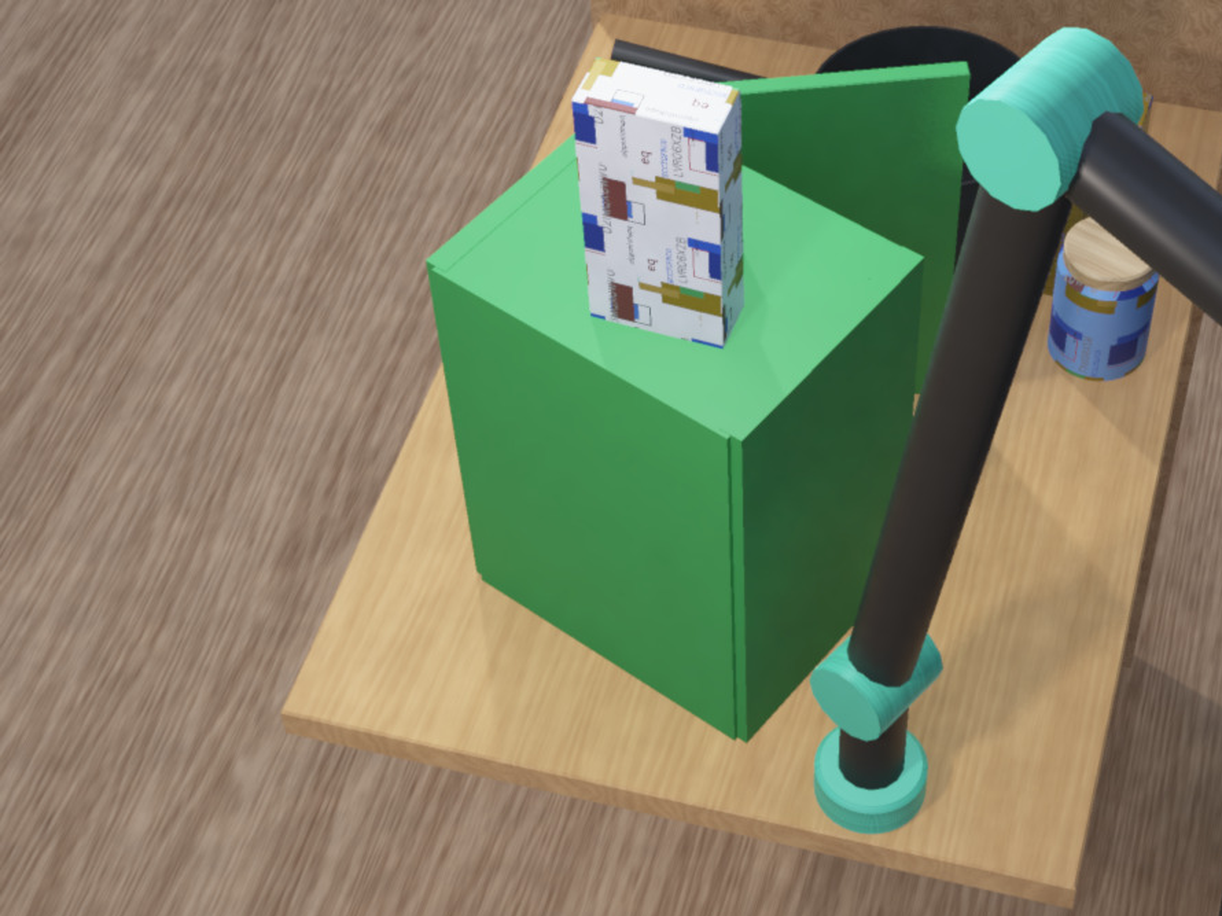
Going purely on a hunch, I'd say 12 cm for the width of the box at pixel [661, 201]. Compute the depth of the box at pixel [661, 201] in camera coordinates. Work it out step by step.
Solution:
True size ~ 9.8 cm
Edges: (581, 204), (742, 201)
Apparent size = sqrt((742 - 581)**2 + (204 - 201)**2) = 161 px
Focal length ~ 2380 px
Distance from the camera = focal length * true size / apparent size = 2380 * 9.8 / 161 = 144.9 cm
